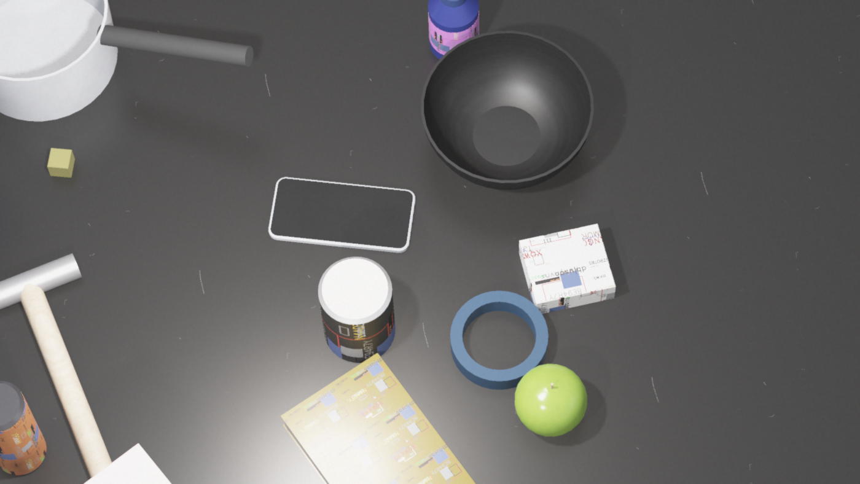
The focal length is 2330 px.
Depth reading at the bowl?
Close to 253 cm.

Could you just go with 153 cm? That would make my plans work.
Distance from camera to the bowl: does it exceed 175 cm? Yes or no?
Yes

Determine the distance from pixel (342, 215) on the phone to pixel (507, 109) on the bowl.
Roughly 22 cm.

